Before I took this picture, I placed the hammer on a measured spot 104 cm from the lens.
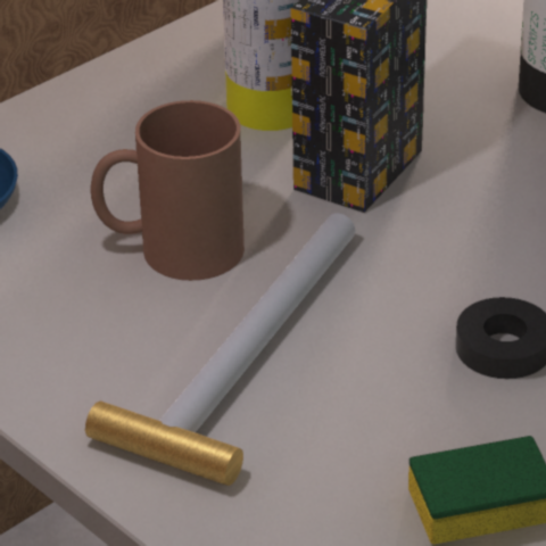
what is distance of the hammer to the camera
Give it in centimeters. 104 cm
